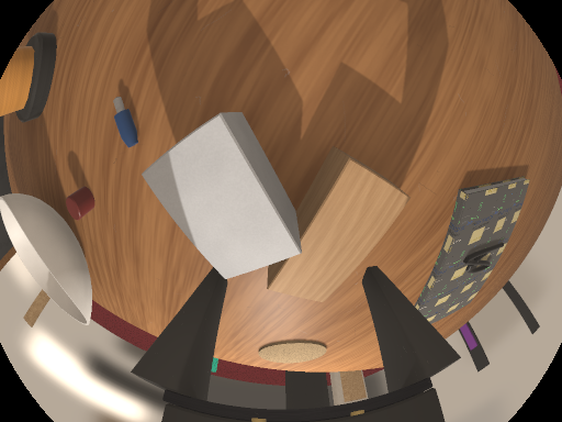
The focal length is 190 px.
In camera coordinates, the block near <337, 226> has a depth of 8.6 centimetres.
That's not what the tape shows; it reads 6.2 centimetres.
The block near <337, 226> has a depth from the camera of 6.2 centimetres.
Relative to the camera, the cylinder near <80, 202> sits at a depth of 6.5 centimetres.
